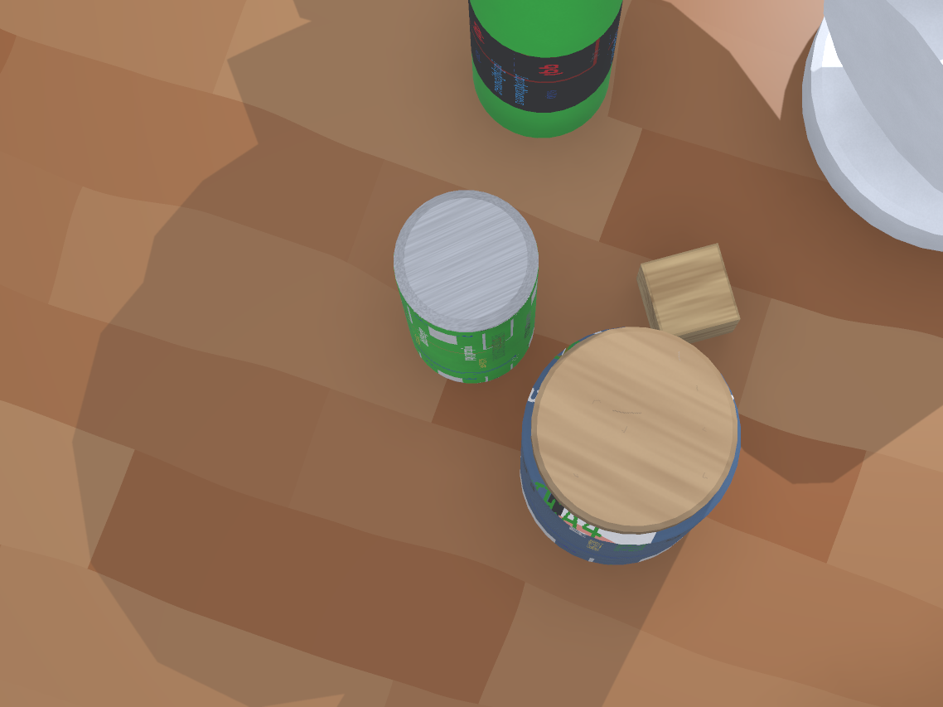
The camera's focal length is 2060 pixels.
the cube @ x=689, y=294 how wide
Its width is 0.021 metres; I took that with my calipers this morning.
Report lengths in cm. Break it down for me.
True span = 2.1 cm (given)
No estimate is needed, so the answer is 2.1 cm.
